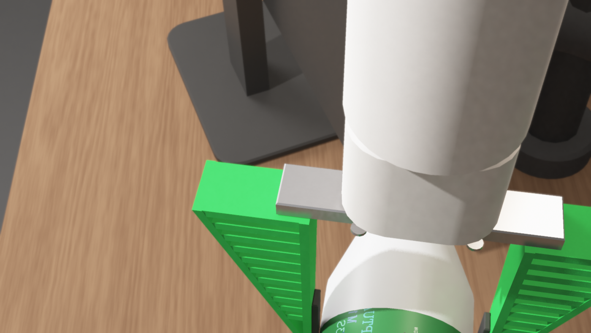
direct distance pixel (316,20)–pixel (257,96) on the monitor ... 24.5 cm.
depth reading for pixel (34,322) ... 72.7 cm.
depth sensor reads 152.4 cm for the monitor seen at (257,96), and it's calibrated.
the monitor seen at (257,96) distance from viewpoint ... 152.4 cm.
